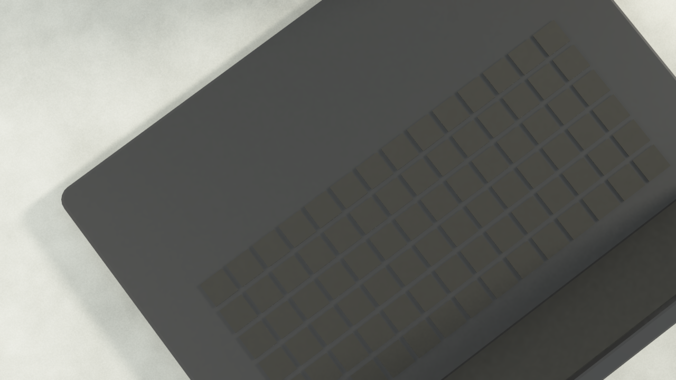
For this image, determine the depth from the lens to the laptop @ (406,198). 859 mm
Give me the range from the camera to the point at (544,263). 854 mm
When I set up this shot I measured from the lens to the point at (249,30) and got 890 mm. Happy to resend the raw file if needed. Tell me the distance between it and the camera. 890 mm
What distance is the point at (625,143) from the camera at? 867 mm
